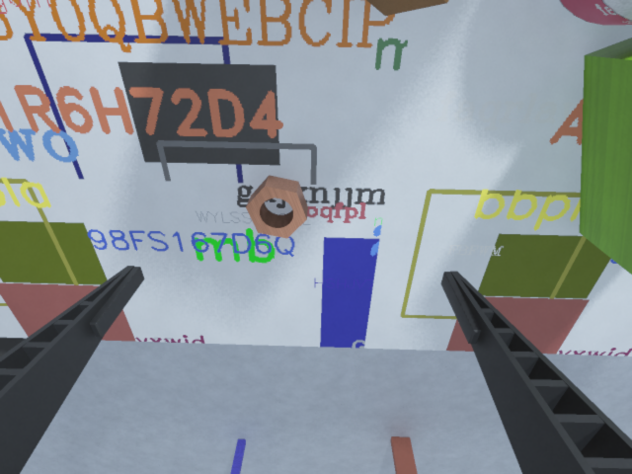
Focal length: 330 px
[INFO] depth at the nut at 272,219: 8.2 inches
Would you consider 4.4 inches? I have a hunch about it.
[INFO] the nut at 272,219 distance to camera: 8.2 inches
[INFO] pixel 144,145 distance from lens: 7.6 inches
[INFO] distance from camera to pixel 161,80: 6.9 inches
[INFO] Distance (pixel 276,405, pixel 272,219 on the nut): 60.9 inches
